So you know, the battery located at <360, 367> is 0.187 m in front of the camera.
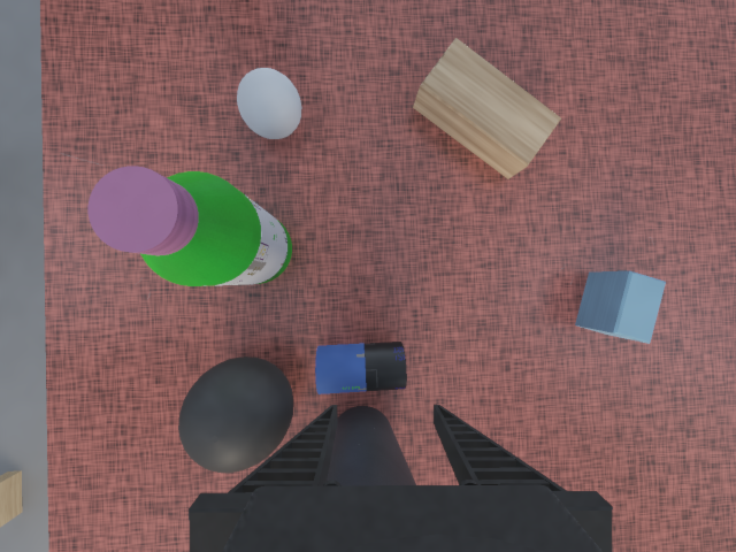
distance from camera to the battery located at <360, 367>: 0.187 m
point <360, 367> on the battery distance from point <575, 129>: 0.255 m
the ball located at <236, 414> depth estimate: 0.153 m
